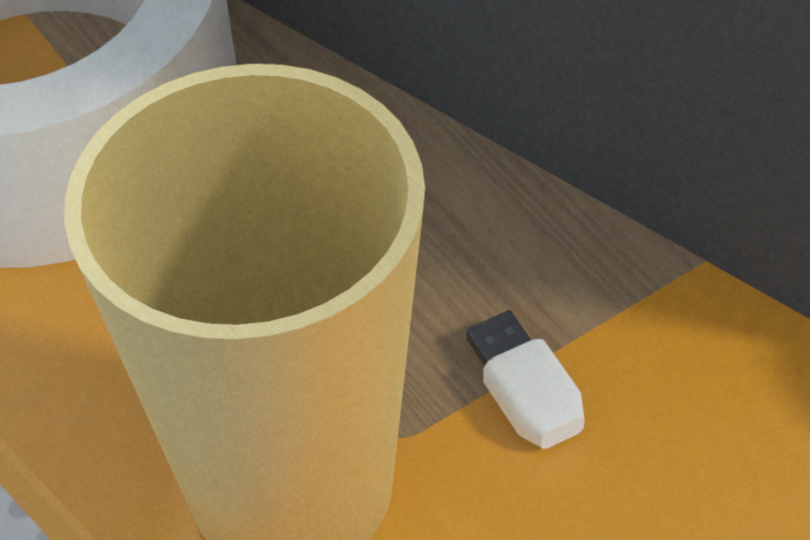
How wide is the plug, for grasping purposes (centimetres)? 1.7
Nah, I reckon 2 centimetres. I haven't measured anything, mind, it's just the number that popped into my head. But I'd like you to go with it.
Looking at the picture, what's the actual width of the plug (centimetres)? 1.7
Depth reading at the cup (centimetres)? 37.9
